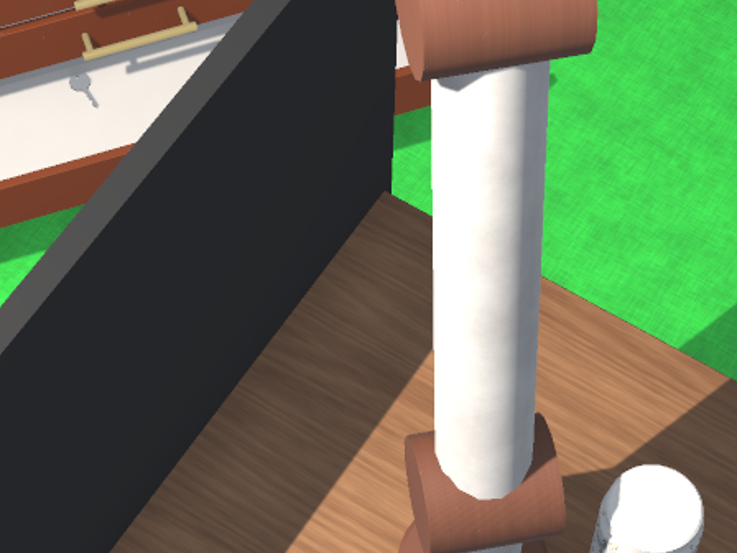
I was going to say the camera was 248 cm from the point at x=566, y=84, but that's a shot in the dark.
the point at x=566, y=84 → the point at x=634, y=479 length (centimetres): 150
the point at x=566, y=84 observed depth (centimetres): 305
